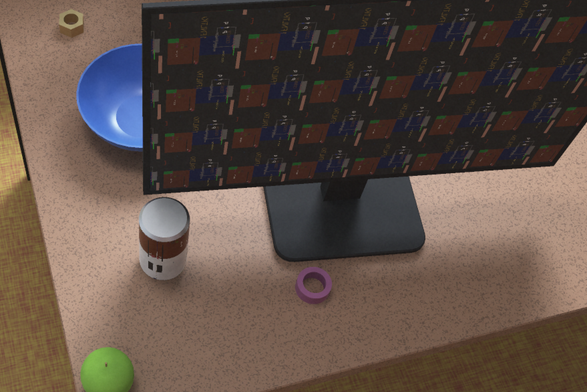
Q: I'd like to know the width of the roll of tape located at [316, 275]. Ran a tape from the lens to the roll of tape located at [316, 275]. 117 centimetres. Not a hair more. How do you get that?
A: Distance from the camera = 117.0 cm (from the question)
Edge pixels: (296, 279), (329, 290)
Size in the image = sqrt((329 - 296)^2 + (290 - 279)^2) = 35 px
Focal length: about 850 px
Real size = distance from the camera * size in the image / focal length = 117.0 * 35 / 850 = 4.8 cm
